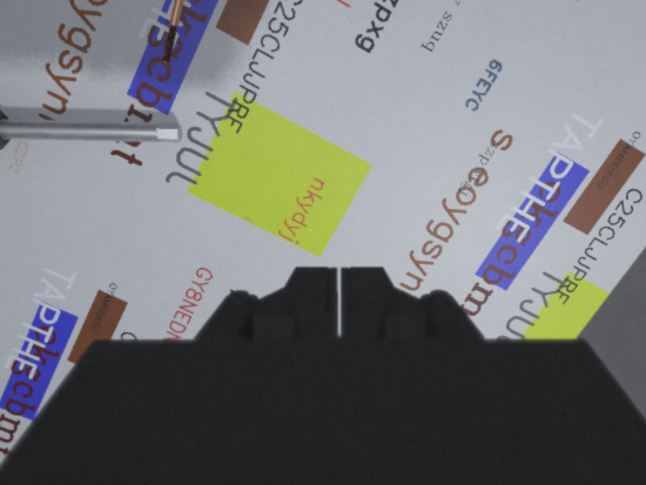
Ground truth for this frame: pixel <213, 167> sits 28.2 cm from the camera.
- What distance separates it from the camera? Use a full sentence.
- Relative to the camera, pixel <213, 167> sits at a depth of 28.2 cm.
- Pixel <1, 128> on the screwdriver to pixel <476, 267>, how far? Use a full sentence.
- The 3D distance between pixel <1, 128> on the screwdriver and pixel <476, 267> comes to 24.3 cm.
